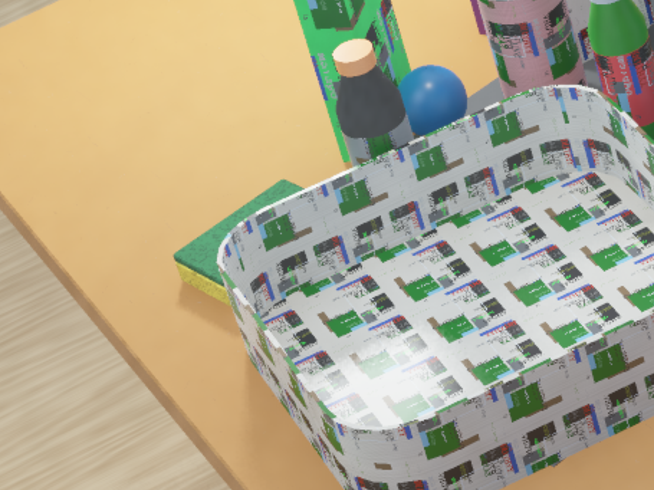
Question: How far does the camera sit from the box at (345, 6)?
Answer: 2.78 m

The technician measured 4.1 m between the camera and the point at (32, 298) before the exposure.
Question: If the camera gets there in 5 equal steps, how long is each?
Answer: 0.82 m

